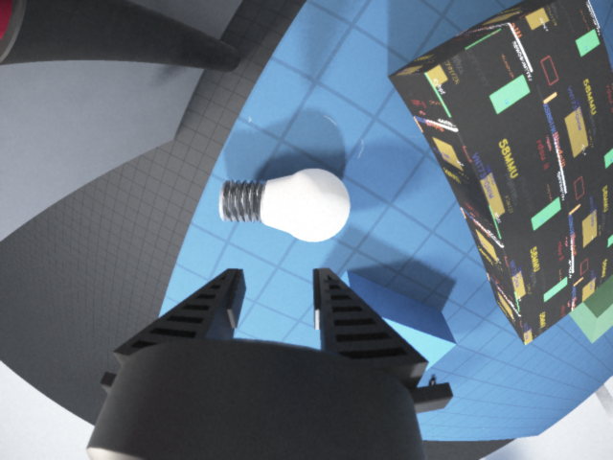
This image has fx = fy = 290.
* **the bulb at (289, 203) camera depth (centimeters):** 15.3
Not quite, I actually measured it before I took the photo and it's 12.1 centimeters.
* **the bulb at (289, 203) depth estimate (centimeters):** 12.1
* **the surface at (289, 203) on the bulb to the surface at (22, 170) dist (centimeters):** 34.7
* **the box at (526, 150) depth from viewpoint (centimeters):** 8.8
